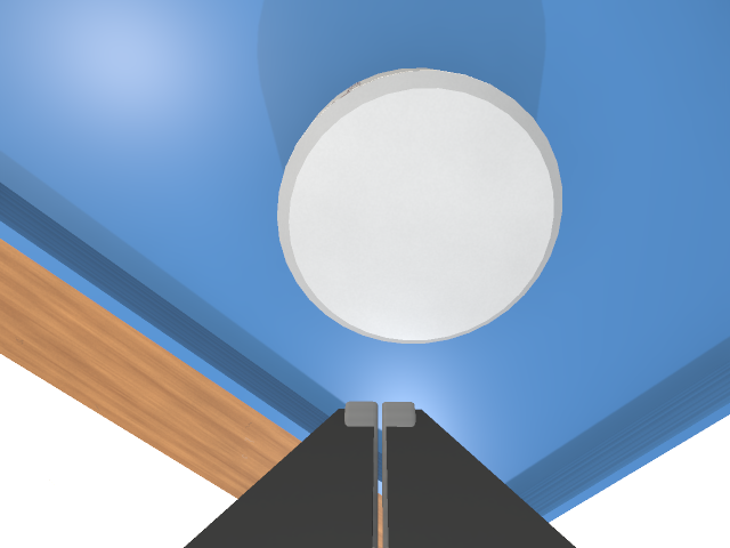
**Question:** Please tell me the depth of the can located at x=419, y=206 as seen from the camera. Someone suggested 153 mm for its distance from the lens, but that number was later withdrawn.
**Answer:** 130 mm

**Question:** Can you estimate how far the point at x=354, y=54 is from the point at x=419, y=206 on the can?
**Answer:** 56 mm

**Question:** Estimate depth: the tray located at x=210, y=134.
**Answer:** 155 mm

